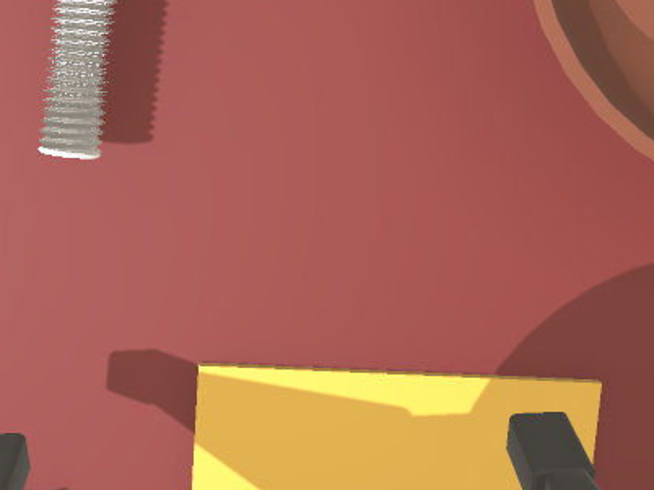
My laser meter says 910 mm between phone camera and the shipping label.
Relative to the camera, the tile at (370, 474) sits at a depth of 198 mm.
